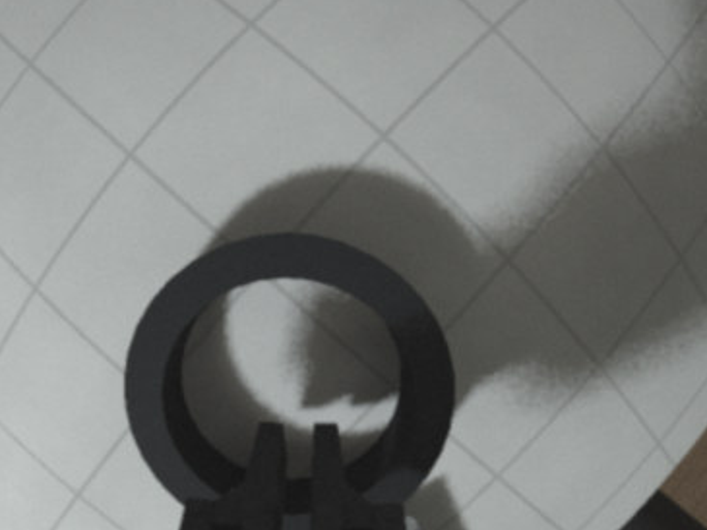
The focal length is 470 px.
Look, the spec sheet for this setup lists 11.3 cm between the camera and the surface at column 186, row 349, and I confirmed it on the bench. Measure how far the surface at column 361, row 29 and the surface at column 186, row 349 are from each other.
9.3 cm

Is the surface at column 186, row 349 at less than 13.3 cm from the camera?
yes

